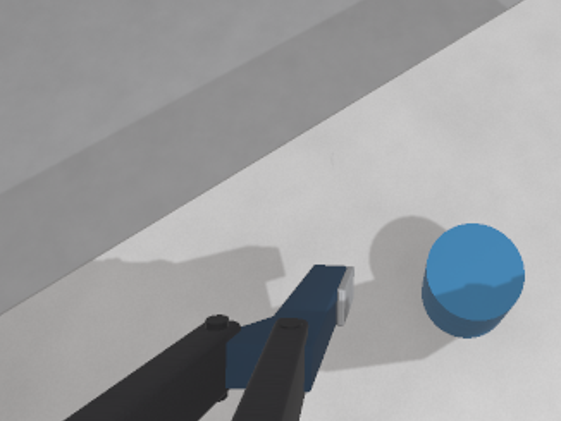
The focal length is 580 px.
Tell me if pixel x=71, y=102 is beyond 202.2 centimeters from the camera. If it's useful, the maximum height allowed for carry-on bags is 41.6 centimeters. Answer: No
